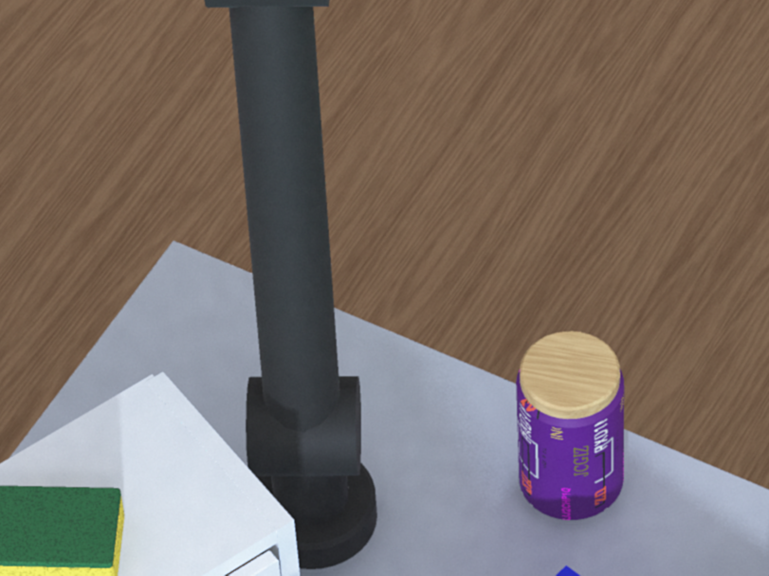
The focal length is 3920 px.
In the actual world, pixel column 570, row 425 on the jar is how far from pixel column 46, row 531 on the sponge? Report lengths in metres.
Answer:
0.45 meters
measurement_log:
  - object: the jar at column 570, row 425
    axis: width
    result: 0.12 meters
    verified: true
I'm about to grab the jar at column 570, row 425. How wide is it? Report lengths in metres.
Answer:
0.12 meters
